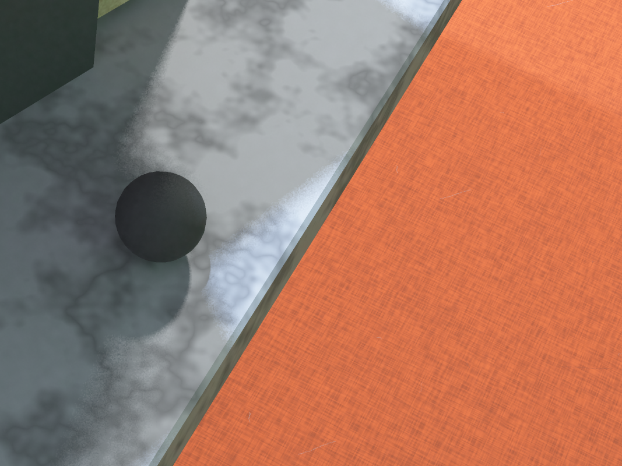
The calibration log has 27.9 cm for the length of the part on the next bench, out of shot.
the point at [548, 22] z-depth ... 158.7 cm
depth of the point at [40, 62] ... 52.3 cm
